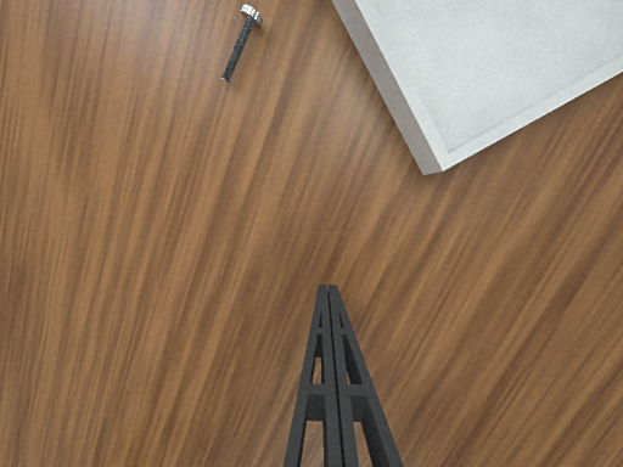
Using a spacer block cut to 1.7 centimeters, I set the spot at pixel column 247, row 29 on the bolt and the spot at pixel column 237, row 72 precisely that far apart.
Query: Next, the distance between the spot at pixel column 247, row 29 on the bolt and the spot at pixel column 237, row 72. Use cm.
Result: I get 1.7 centimeters.
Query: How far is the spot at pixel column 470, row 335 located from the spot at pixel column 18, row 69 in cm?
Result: 27 centimeters
